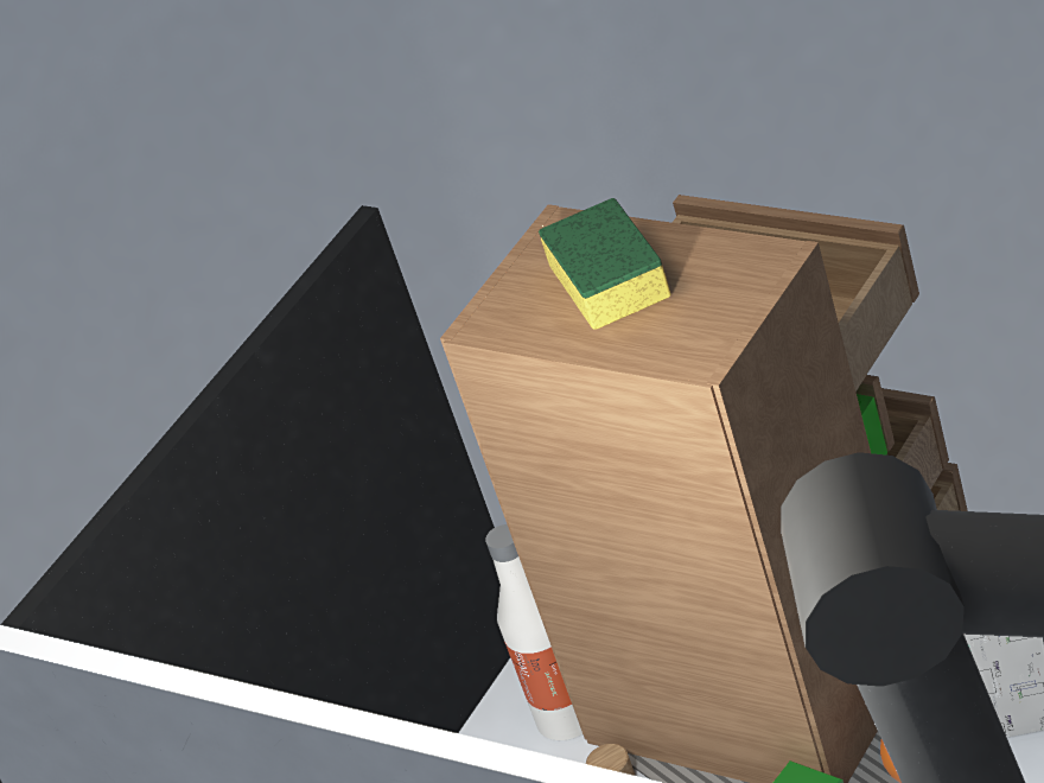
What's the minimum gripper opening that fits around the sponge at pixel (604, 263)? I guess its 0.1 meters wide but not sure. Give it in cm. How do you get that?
Depth ~ 232.3 cm
Edge pixels: (561, 281), (648, 243)
Size in the image = sqrt((648 - 561)**2 + (281 - 243)**2) = 95 px
Focal length ~ 2890 px
True size = depth * size in the image / focal length = 232.3 * 95 / 2890 = 7.6 cm
